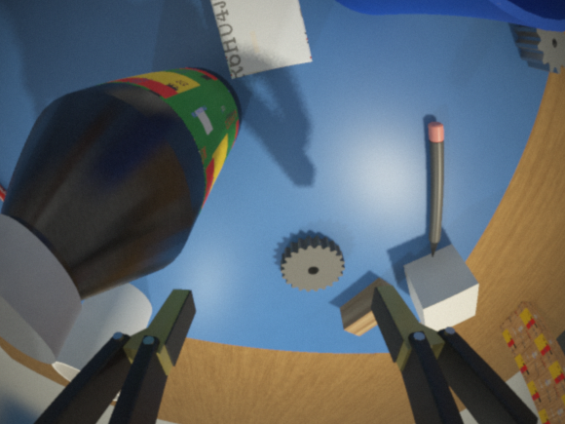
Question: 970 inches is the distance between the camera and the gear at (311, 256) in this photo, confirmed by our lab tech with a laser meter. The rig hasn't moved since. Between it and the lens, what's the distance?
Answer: It looks closer to 8 inches, so I'd double-check that 970 inches.

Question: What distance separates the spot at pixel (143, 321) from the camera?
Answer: 9 inches or so.

